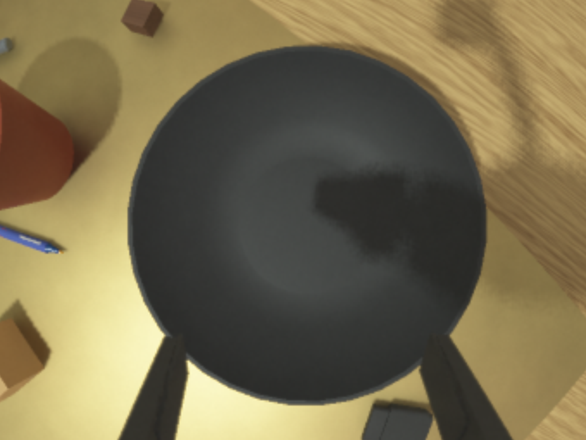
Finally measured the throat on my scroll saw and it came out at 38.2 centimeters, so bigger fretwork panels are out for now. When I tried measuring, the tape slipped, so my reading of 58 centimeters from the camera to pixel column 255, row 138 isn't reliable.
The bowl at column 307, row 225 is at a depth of 24.8 centimeters.
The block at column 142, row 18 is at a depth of 23.7 centimeters.
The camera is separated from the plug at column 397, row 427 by 24.2 centimeters.
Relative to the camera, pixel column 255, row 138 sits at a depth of 24.4 centimeters.
